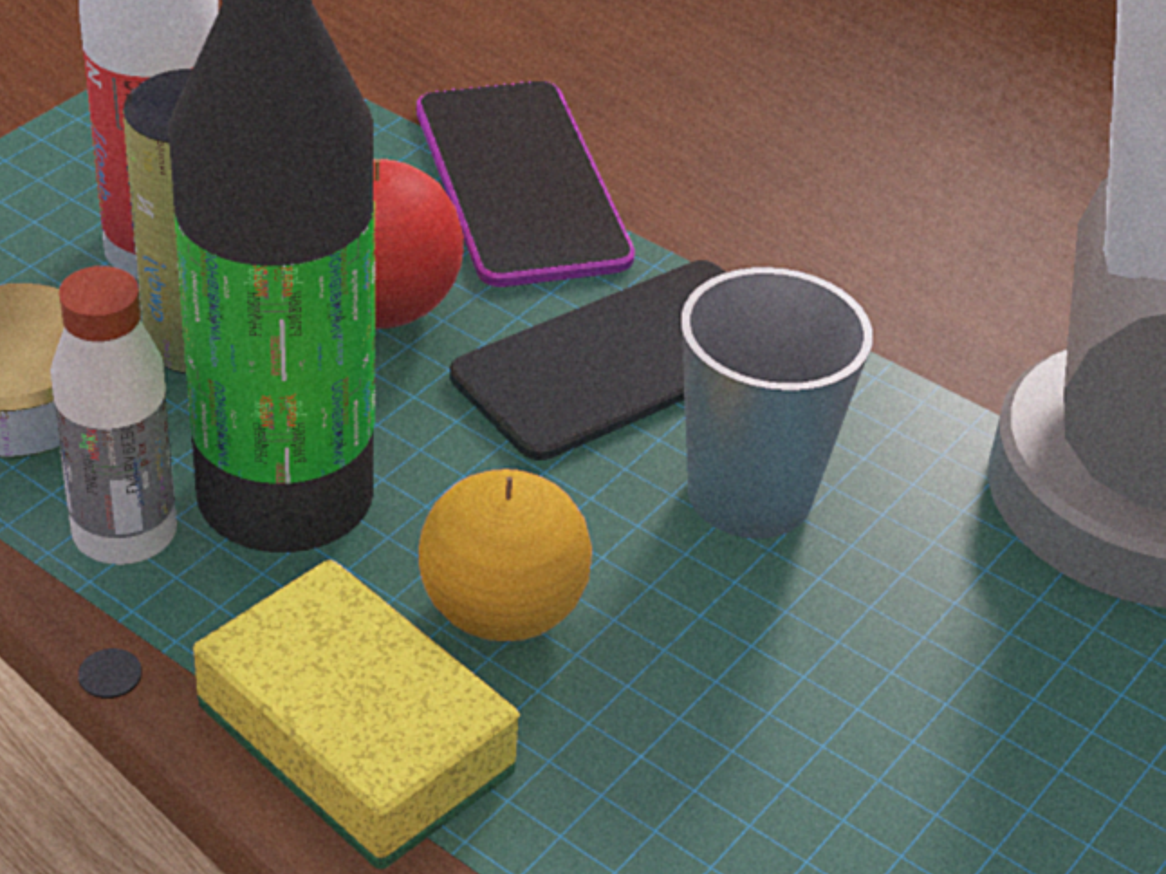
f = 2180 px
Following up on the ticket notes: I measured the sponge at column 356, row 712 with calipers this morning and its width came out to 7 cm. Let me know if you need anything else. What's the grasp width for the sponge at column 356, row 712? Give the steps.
Real span = 7.0 cm (from the question)
There's nothing to calculate: the width is 7.0 cm.
